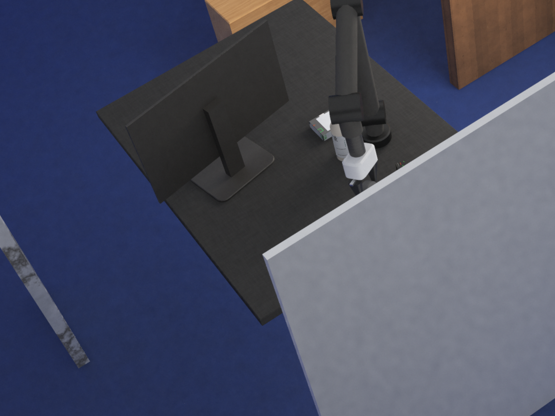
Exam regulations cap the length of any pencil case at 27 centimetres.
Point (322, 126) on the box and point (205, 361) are 105 centimetres apart.
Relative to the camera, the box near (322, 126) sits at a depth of 315 centimetres.
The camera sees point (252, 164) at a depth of 313 centimetres.
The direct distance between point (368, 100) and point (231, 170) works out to 46 centimetres.
